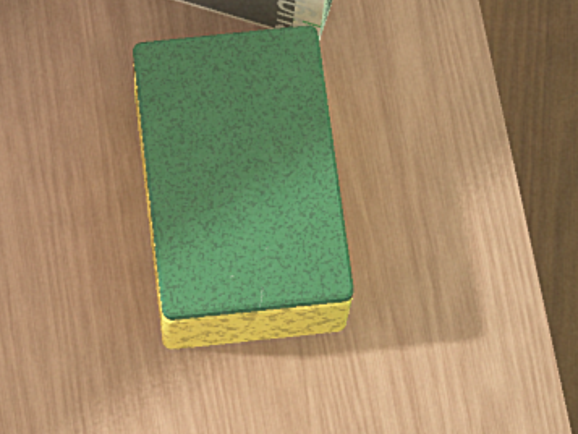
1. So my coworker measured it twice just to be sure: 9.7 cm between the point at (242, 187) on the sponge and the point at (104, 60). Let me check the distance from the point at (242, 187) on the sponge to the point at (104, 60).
It's 9.7 cm, as stated.
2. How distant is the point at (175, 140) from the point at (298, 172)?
It comes to 4.6 cm.
